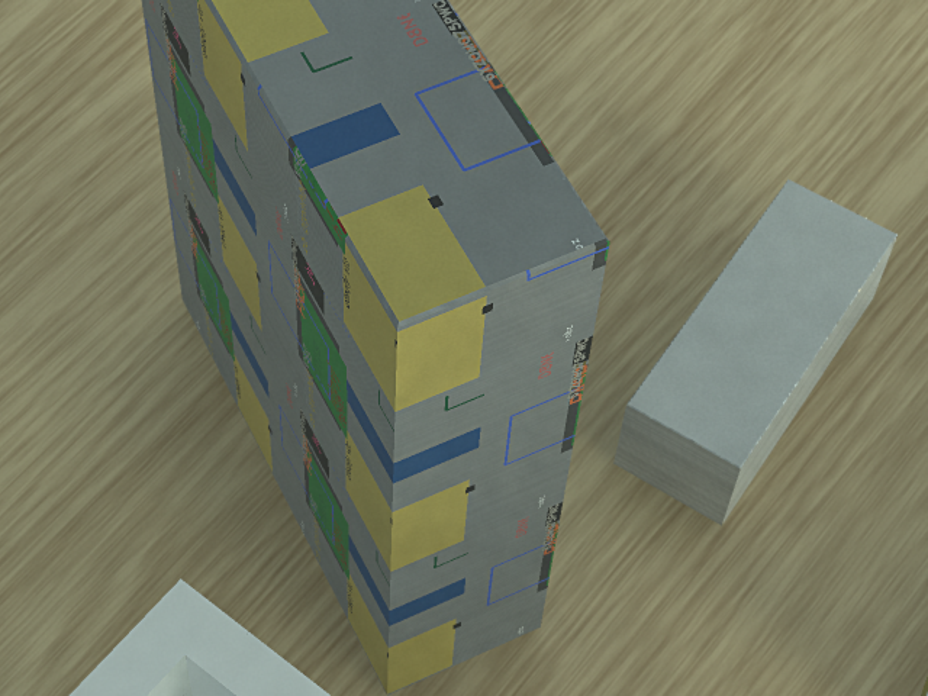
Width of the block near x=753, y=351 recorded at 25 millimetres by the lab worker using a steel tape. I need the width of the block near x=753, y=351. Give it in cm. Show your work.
Actual size = 2.5 cm (as stated)
No estimate is needed, so the answer is 2.5 cm.
